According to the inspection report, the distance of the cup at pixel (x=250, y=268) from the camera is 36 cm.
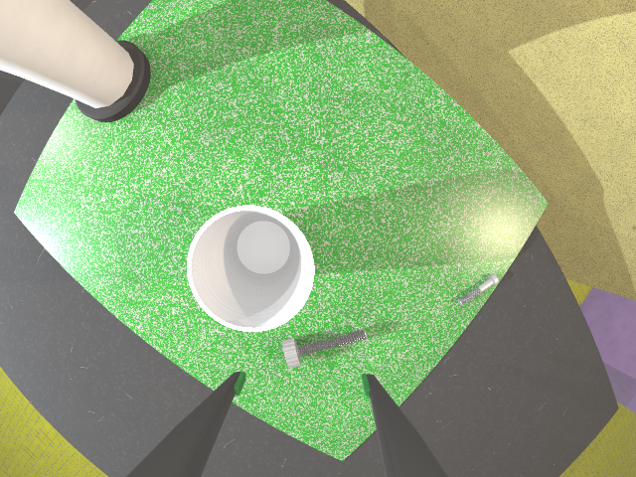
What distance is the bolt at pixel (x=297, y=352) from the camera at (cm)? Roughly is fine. 36
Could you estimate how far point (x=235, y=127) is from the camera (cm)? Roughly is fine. 35
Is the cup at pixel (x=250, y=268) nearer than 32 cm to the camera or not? No.
